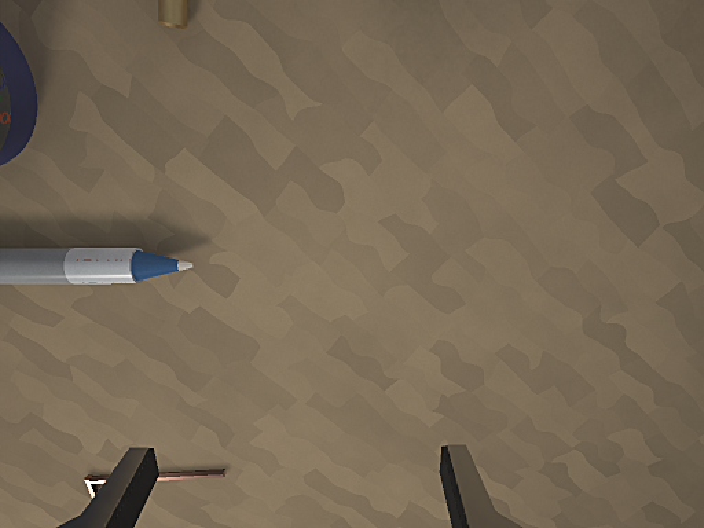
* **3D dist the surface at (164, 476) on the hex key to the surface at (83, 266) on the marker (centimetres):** 13.1
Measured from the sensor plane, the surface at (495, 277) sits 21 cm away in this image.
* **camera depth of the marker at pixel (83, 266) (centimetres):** 19.1
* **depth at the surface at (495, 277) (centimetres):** 21
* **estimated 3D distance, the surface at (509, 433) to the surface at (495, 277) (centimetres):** 9.7
